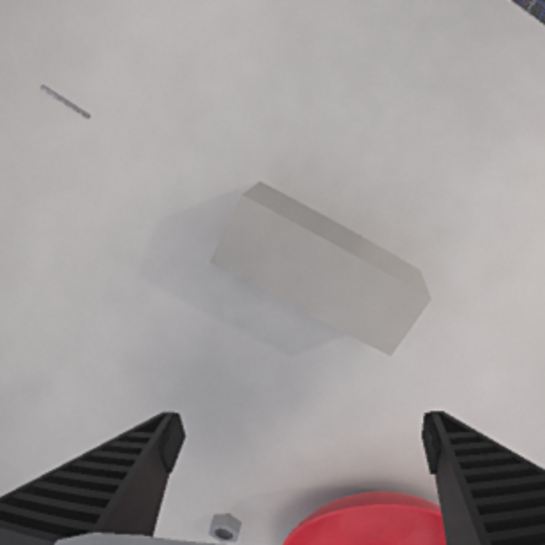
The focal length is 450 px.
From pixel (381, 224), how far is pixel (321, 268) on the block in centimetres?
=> ~5.4 centimeters
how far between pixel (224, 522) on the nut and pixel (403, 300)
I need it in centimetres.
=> ~25.8 centimeters
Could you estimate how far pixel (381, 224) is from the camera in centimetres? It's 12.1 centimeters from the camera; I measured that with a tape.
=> 12.1 centimeters
